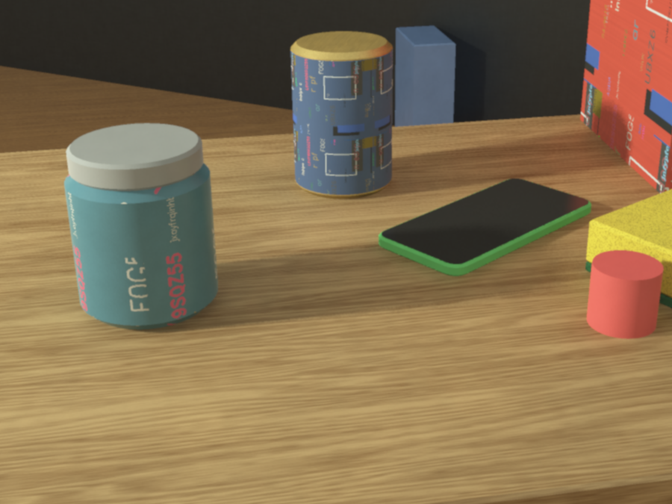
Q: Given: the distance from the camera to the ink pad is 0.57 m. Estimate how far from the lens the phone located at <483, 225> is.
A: 0.672 m.
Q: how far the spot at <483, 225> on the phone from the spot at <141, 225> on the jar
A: 0.244 m.
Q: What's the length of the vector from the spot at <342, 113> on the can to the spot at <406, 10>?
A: 2.568 m.
